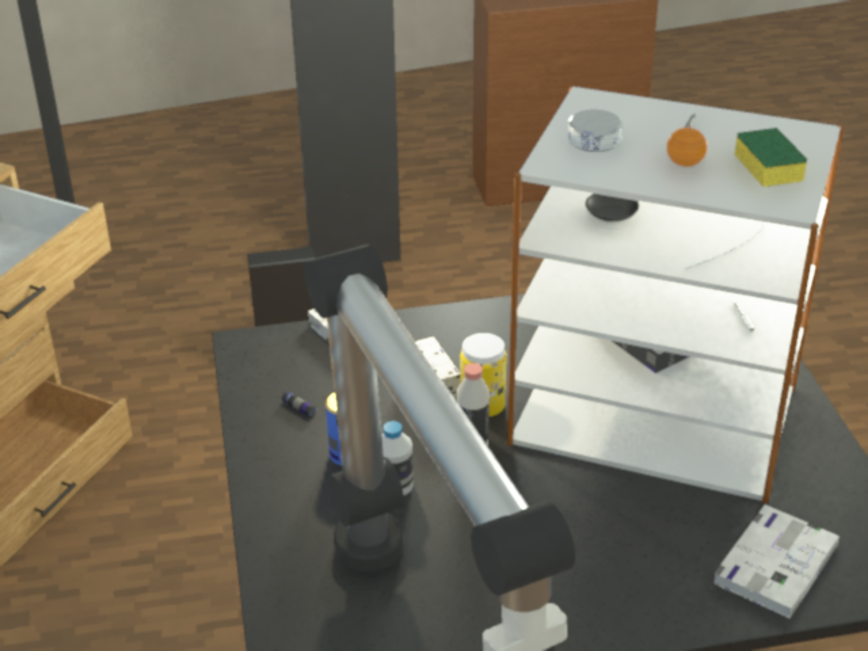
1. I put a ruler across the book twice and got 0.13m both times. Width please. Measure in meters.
0.13m.
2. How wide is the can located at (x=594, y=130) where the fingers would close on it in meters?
About 0.08m.
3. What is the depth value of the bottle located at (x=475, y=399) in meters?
About 2.31m.
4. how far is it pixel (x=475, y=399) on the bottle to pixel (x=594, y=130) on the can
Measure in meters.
About 0.5m.
